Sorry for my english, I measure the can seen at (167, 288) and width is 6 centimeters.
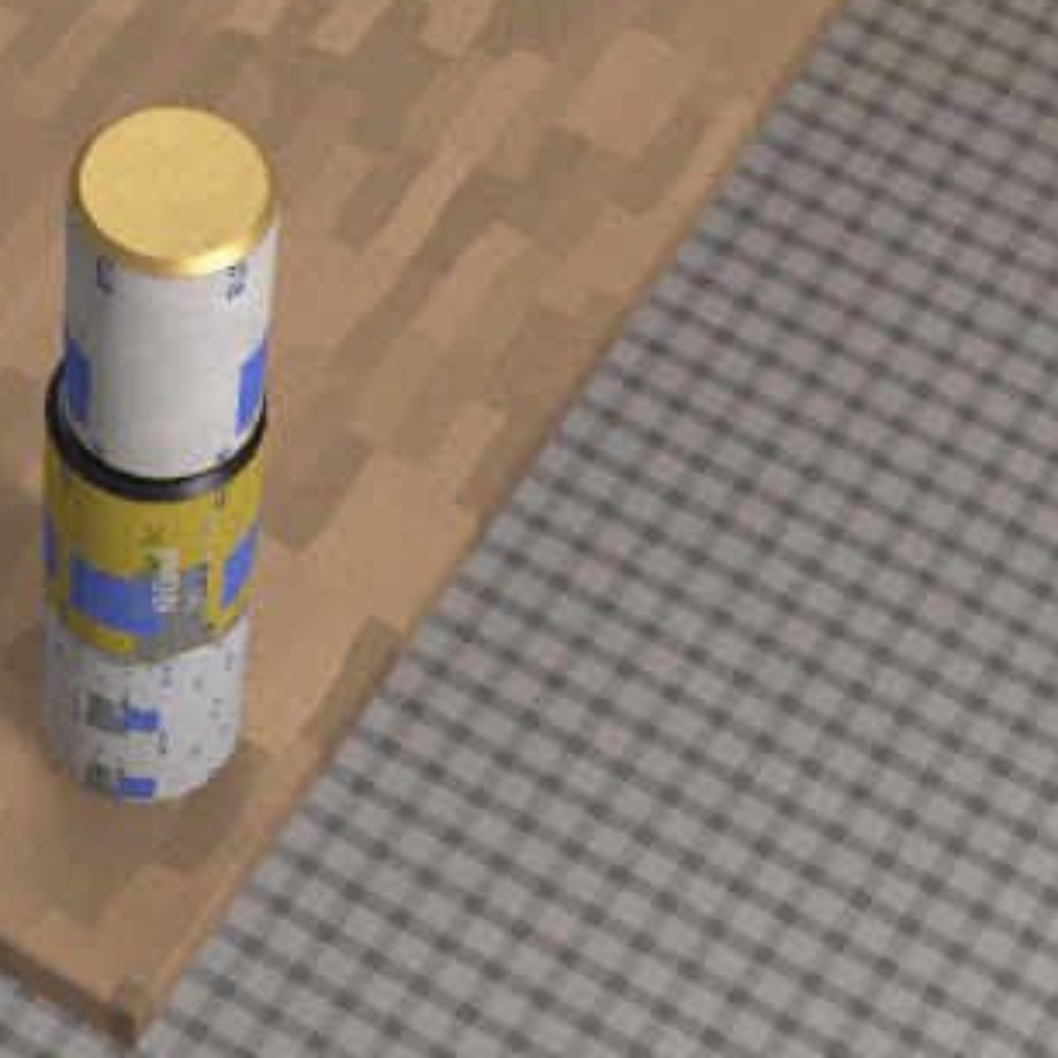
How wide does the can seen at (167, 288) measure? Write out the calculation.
Real size = 6.0 cm (as stated)
Answer: 6.0 cm
